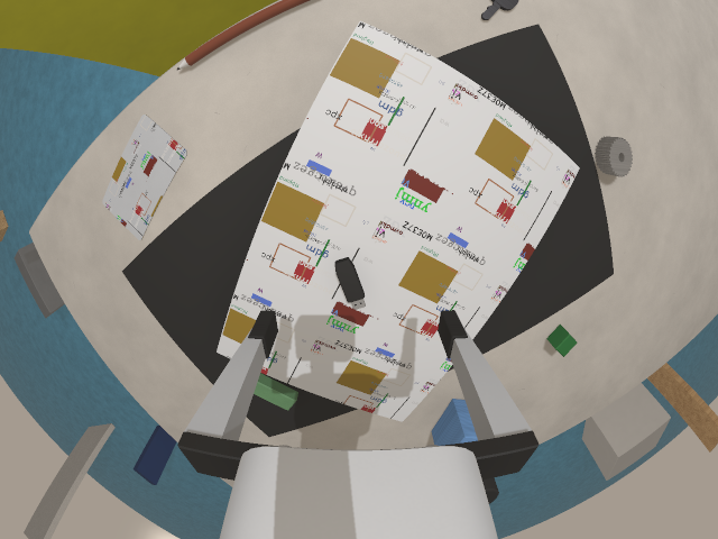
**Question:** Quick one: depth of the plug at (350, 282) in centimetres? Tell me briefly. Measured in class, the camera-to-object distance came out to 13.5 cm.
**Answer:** The plug at (350, 282) is at a depth of 13.5 cm.

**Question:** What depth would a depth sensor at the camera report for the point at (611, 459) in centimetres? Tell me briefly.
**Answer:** Seen from the camera, the point at (611, 459) lies at a depth of 83.8 cm.

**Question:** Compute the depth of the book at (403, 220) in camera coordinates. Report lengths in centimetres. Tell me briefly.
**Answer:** Along the camera's viewing axis, the book at (403, 220) is 13 cm out.

